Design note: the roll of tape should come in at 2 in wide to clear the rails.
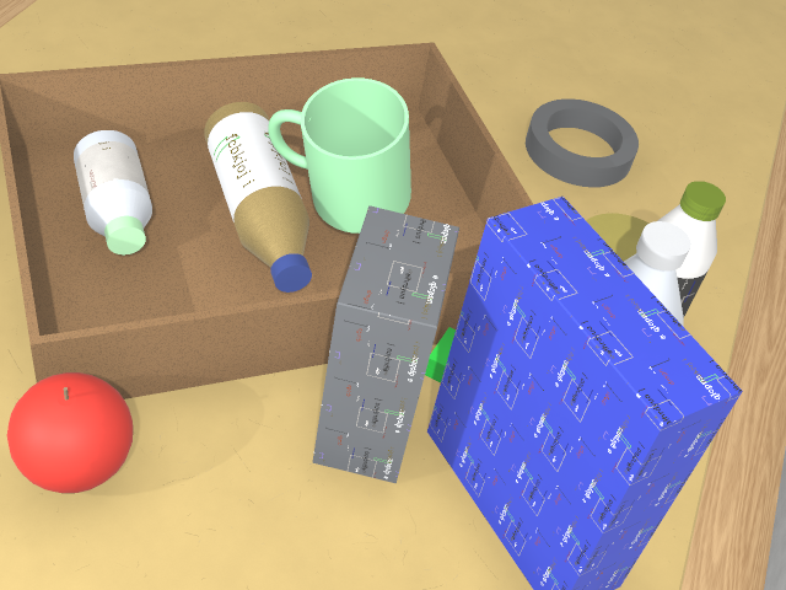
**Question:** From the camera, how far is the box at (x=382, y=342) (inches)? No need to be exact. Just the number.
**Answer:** 25

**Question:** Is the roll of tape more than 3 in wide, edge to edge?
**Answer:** Yes.

